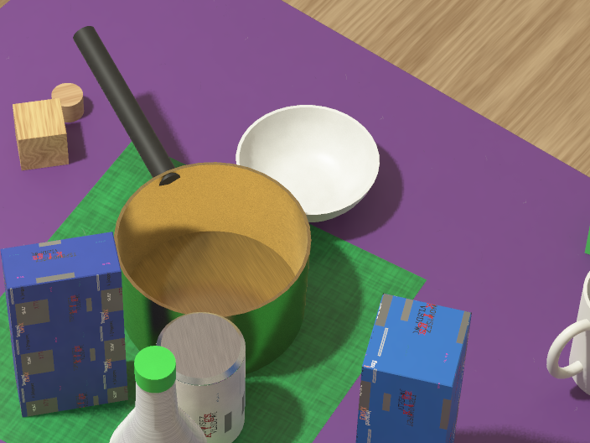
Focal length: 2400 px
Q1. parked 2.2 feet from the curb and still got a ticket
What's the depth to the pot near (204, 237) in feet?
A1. 7.2 feet.

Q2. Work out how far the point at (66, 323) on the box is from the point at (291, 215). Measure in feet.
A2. 0.8 feet.

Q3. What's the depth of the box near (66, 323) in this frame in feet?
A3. 6.5 feet.

